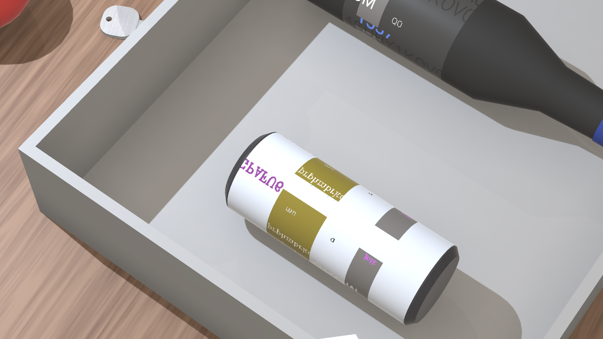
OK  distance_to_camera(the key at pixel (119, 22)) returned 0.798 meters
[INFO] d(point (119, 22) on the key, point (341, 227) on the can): 0.222 meters.
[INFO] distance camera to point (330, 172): 0.694 meters.
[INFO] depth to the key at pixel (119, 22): 0.798 meters.
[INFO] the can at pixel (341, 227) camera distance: 0.674 meters.
